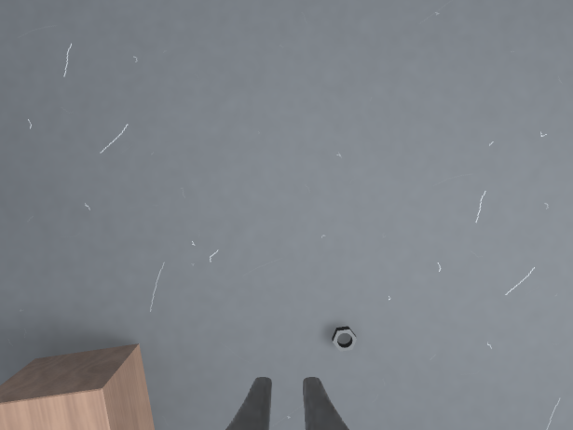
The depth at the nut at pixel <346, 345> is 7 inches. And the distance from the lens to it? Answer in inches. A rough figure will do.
7 inches

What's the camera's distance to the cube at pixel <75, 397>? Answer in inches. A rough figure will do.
6 inches

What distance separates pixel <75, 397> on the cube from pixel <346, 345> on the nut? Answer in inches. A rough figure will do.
3 inches

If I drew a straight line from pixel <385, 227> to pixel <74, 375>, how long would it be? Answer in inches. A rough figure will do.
4 inches

